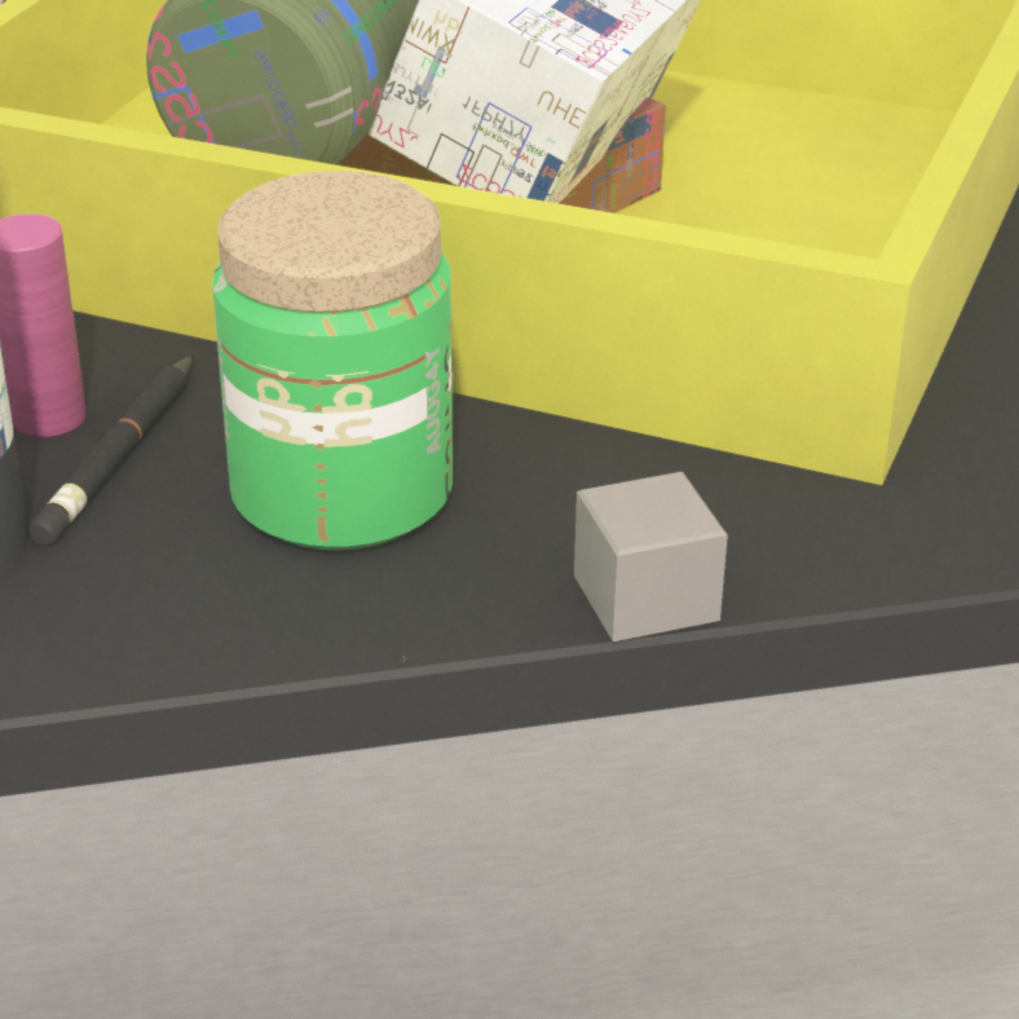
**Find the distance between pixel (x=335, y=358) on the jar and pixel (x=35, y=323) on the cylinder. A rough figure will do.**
13 centimeters

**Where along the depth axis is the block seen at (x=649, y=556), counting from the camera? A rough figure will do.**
60 centimeters

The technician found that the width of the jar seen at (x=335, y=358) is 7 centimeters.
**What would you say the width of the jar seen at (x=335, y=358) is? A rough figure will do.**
7 centimeters

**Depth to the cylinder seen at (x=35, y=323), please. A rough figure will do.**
68 centimeters

